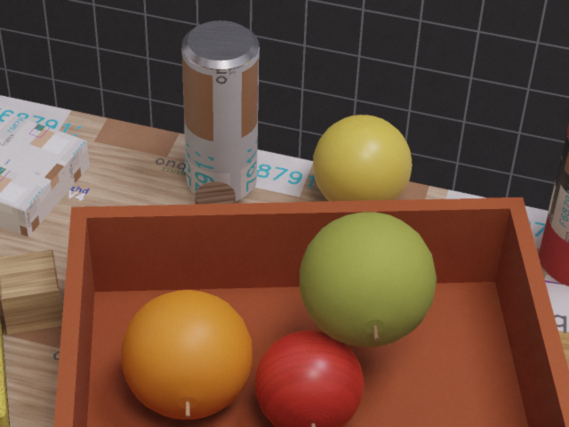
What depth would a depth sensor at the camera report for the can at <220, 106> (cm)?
91.7 centimeters
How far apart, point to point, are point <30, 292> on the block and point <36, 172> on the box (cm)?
12.7 centimeters
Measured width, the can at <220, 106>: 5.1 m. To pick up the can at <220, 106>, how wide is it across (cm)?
About 5.1 centimeters, going by the photo. Is 5.1 m a typo?
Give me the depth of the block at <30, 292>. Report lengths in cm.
87 centimeters
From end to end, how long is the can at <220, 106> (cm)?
11.8 centimeters
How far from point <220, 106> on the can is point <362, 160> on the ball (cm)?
10.6 centimeters
